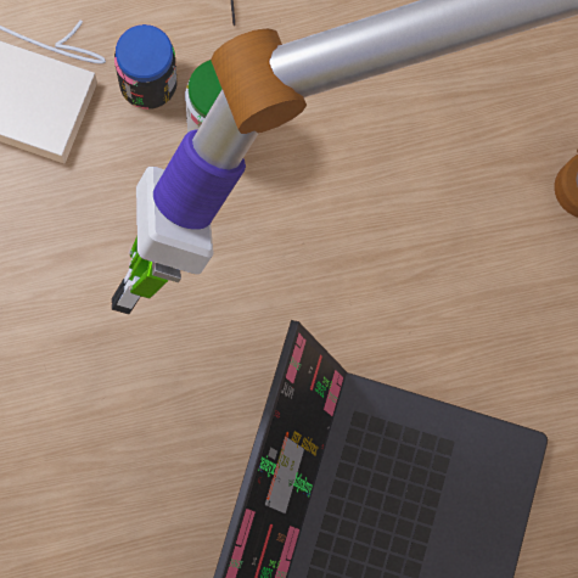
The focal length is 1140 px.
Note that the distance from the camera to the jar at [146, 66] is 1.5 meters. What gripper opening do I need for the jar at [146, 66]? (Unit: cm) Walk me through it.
Distance from the camera ≈ 150.0 cm (your figure)
Edges: (116, 68), (175, 64)
Apparent size = sqrt((175 - 116)^2 + (68 - 64)^2) = 59 px
True size = distance from the camera * apparent size / focal length = 150.0 * 59 / 1140 = 7.8 cm
